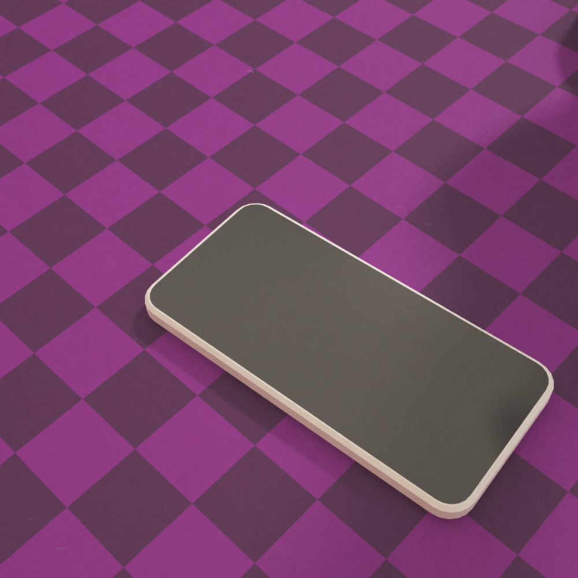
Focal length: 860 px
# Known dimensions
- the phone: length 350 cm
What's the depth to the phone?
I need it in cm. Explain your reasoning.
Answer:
350 cm can't be right, so I'll go by the picture.
True span ≈ 14.1 cm
Opposite edges: (202, 241), (510, 455)
Span in the image = √((510 - 202)² + (455 - 241)²) = 375 px
Distance = focal length · true span / span in the image = 860 · 14.1 / 375 = 32.3 cm
